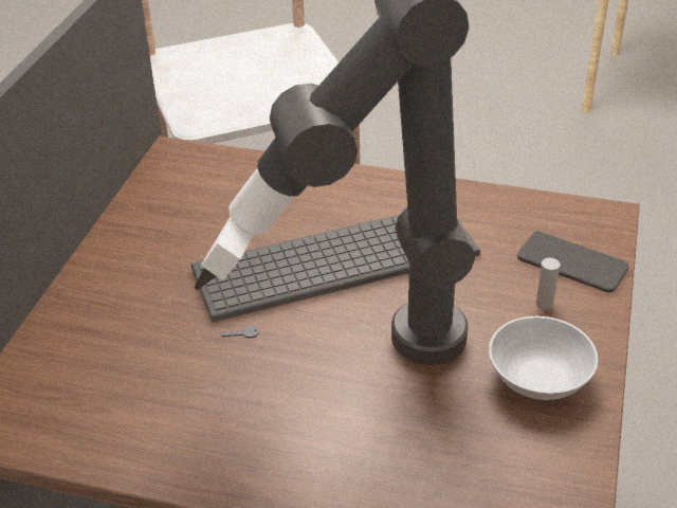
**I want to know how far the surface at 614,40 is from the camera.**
333.9 centimetres.

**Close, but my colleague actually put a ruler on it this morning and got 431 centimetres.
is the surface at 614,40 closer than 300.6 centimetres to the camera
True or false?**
False.

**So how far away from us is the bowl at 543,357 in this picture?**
186.5 centimetres.

